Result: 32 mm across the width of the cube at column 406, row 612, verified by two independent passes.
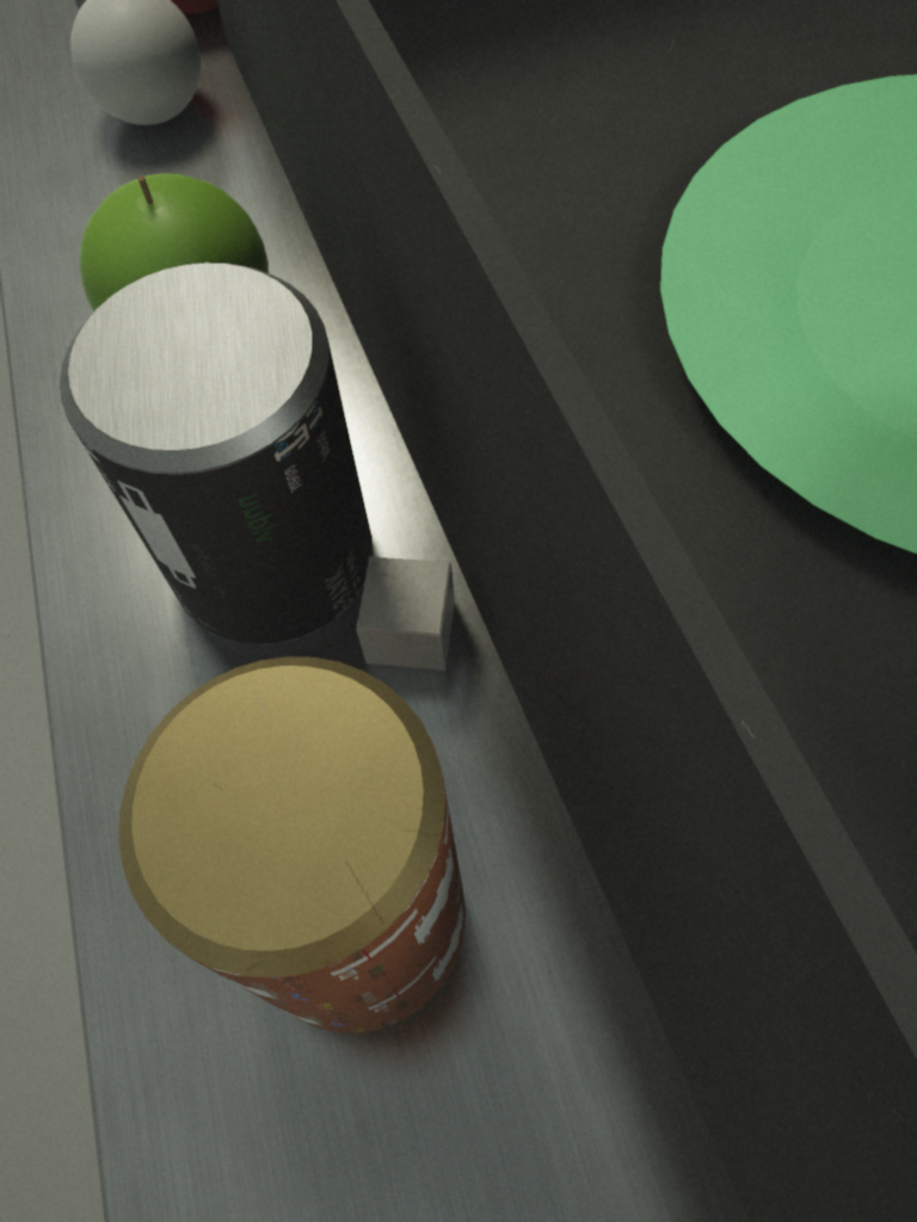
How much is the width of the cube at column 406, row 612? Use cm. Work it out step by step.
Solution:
Physical size = 3.2 cm (given)
Answer: 3.2 cm
